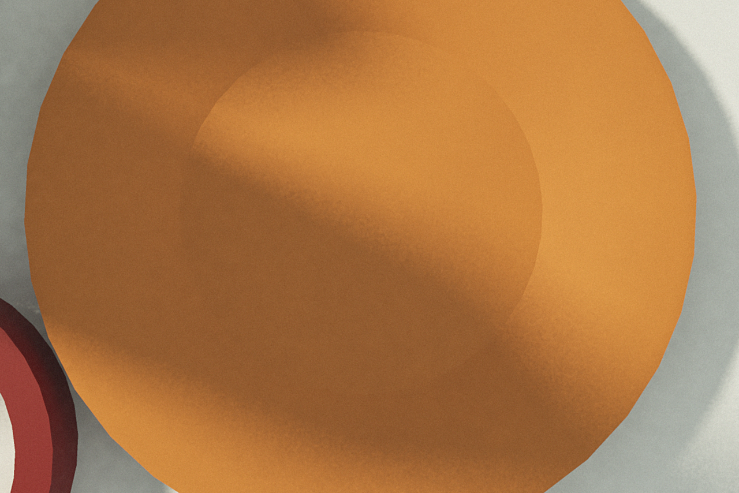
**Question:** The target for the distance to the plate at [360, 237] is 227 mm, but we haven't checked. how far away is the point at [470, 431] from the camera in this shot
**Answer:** Estimated at 288 mm.

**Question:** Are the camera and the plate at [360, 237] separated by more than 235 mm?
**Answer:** Yes

